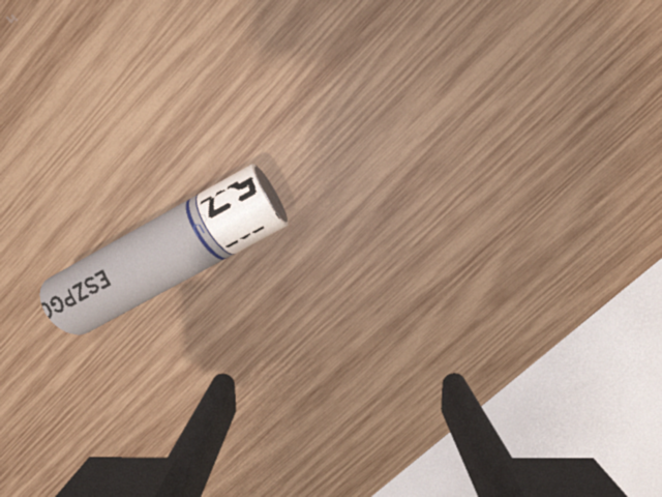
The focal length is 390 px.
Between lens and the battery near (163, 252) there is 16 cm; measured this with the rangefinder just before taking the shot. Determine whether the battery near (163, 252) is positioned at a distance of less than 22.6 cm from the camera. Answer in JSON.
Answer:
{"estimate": true}
